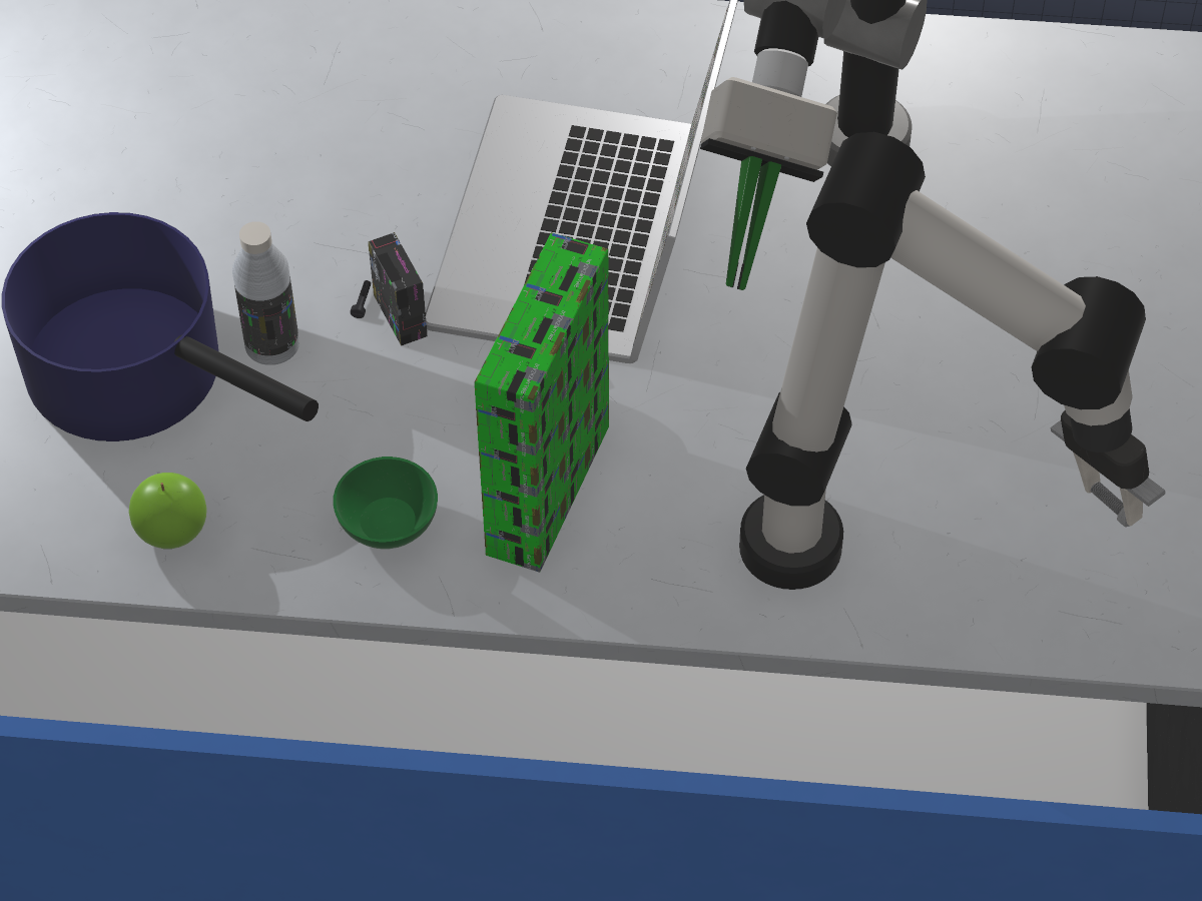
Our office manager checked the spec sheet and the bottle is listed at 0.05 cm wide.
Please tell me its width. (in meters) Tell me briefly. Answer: 0.05 cm can't be right. It looks like about 0.05 m.
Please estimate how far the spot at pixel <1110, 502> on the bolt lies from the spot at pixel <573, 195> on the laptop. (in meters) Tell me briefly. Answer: Estimated: 0.75 m.
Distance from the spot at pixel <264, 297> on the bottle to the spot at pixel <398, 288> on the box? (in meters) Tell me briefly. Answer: Close to 0.13 m.
